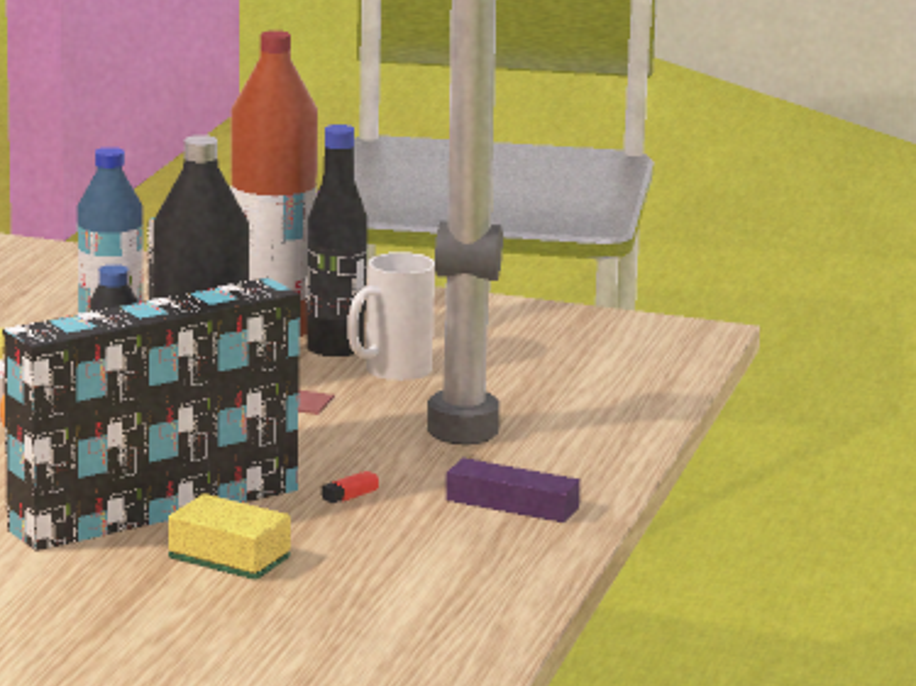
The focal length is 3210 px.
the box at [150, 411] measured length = 0.9ft
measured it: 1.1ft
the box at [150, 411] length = 1.1ft
